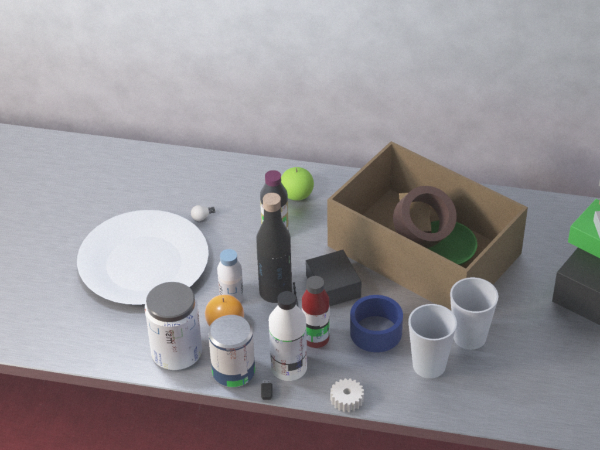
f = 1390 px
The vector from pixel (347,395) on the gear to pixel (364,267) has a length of 0.32 metres.
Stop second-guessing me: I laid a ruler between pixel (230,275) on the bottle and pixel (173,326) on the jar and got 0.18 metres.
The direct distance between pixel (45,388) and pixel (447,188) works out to 1.1 metres.
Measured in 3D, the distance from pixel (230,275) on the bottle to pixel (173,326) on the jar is 0.18 metres.
